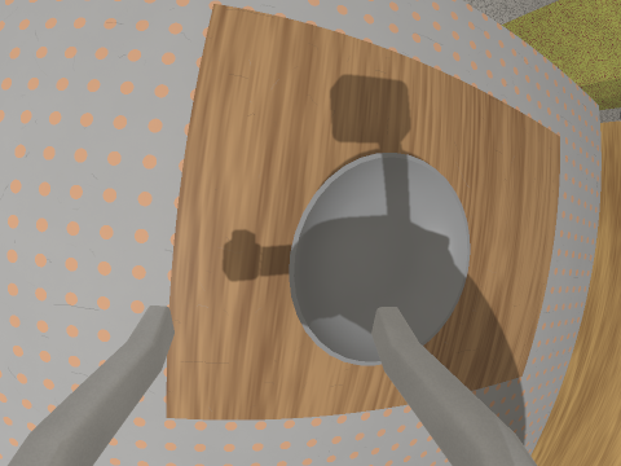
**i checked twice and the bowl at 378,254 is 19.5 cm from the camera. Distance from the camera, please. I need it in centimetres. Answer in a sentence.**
Measured from the camera, the bowl at 378,254 is 19.5 cm away.

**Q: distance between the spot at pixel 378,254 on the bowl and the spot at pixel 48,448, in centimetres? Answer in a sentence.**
The segment joining the spot at pixel 378,254 on the bowl and the spot at pixel 48,448 has a length of 17.9 cm.

